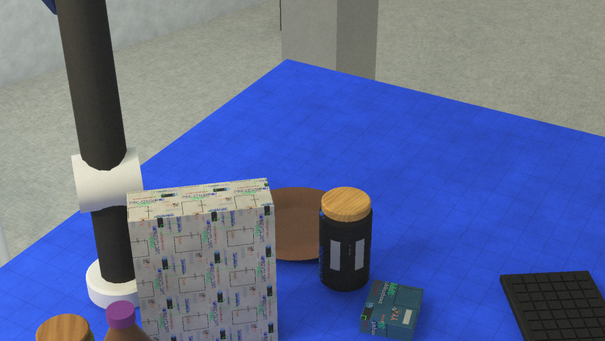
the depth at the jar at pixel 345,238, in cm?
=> 117.8
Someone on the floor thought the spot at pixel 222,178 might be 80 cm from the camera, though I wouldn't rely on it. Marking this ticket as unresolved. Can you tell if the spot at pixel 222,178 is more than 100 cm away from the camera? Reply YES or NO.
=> YES
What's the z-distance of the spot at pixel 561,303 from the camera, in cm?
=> 119.2
